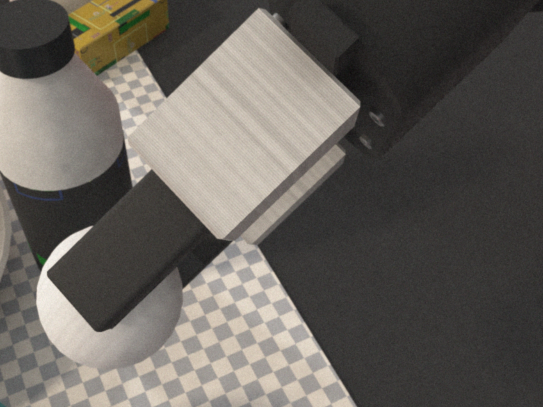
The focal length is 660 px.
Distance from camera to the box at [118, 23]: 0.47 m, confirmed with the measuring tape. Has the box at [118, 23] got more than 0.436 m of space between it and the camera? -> Yep
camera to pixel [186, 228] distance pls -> 0.164 m
